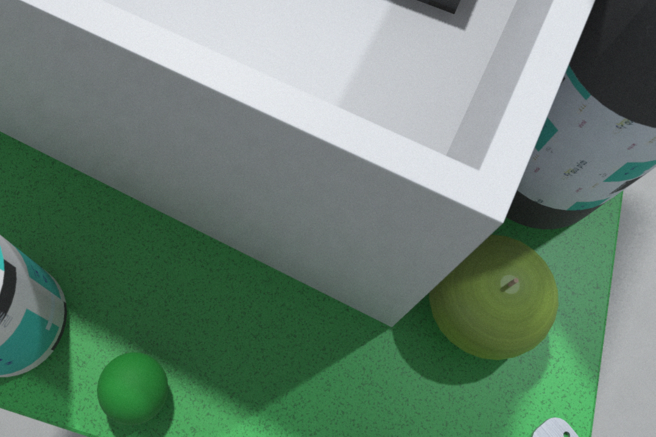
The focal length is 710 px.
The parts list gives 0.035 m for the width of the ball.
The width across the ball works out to 0.035 m.
